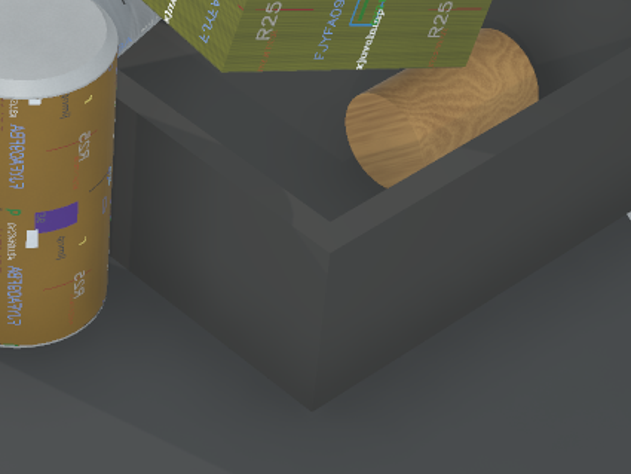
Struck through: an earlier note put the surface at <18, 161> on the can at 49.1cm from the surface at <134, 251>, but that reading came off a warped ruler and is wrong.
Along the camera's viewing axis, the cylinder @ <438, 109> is 109cm out.
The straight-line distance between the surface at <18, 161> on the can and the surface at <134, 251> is 10.1cm.
